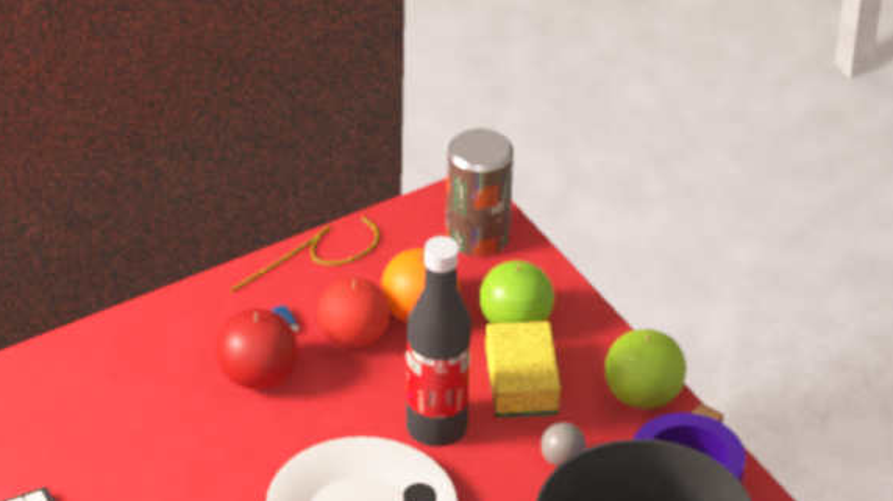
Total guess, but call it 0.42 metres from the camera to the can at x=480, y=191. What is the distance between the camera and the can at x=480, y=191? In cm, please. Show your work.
Physical span ≈ 13.3 cm
Opposite edges: (477, 256), (481, 128)
Span in the image = √((481 − 477)² + (256 − 128)²) = 128 px
Focal length ≈ 3530 px
Depth = focal length × physical span ÷ span in the image = 3530 × 13.3 ÷ 128 = 366.8 cm
